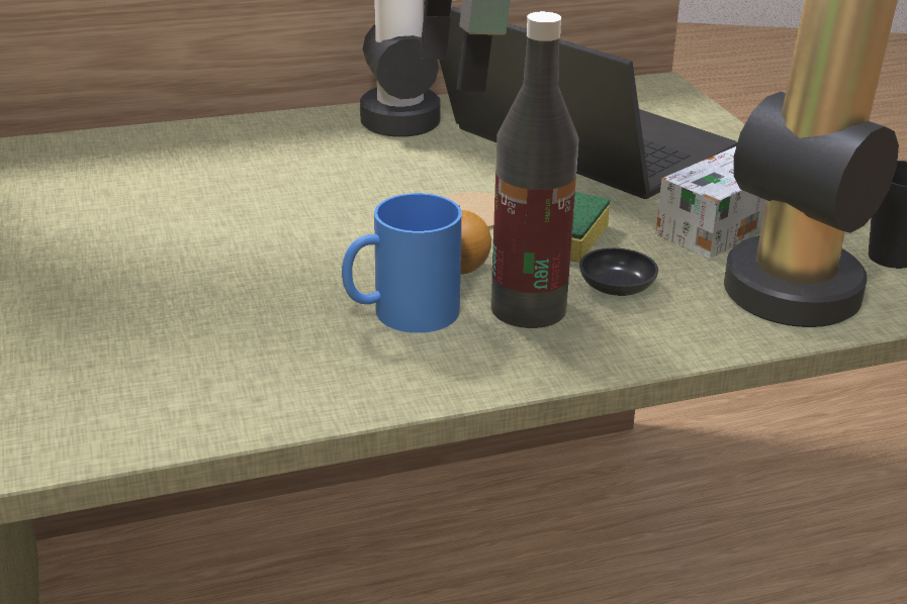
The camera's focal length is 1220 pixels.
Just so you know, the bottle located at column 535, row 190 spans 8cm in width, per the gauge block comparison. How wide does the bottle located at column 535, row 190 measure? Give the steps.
Physical size = 8.0 cm (given)
There's nothing to calculate: the width is 8.0 cm.
